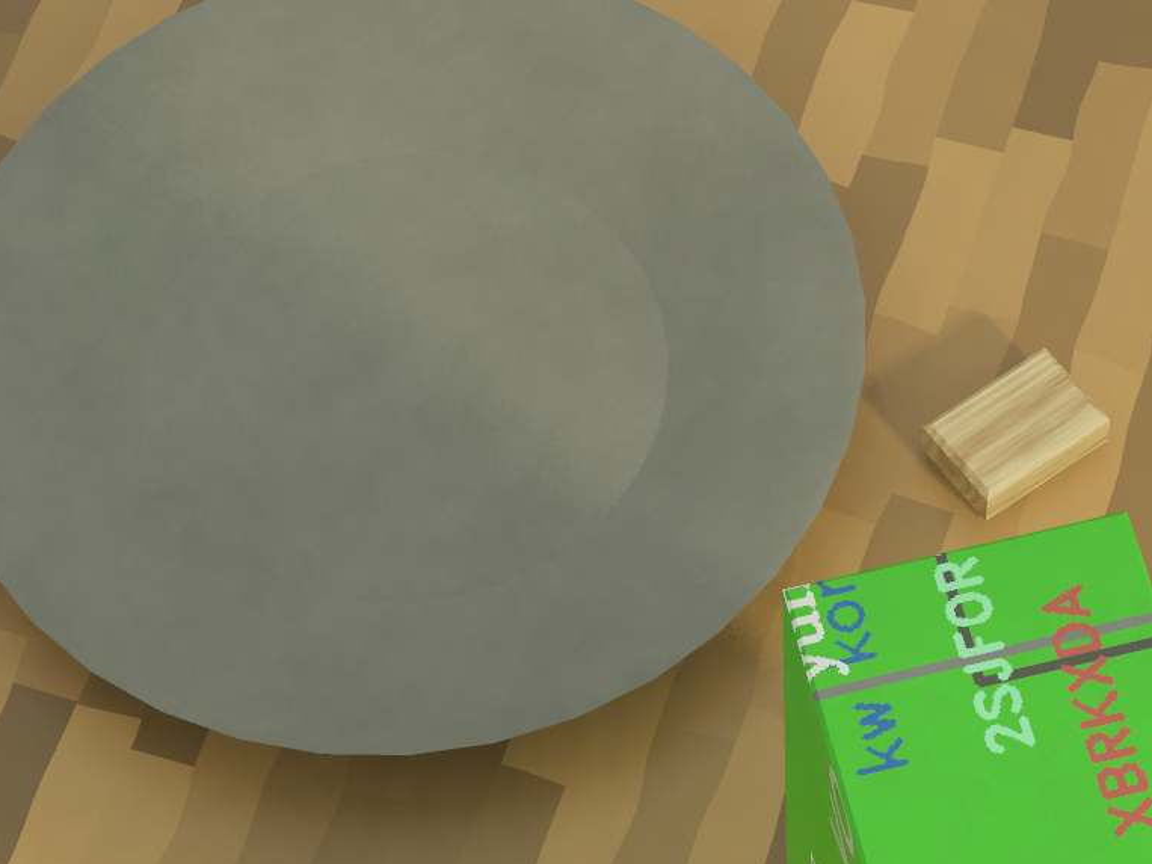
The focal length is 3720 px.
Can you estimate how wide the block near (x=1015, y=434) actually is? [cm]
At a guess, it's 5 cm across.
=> That'd be about 2.4 cm.
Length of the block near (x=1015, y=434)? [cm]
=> I'd put the block near (x=1015, y=434) at 3.5 cm.
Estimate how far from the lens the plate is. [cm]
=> Roughly 82.5 cm from the viewpoint.
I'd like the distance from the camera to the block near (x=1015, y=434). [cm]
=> Its depth is about 80.6 cm.
